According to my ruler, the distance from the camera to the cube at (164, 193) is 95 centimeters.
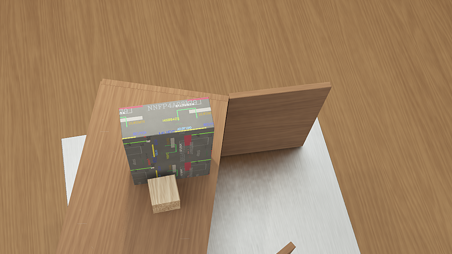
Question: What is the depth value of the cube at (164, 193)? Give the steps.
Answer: Depth = 95.0 cm (from the question)
Answer: 95.0 cm
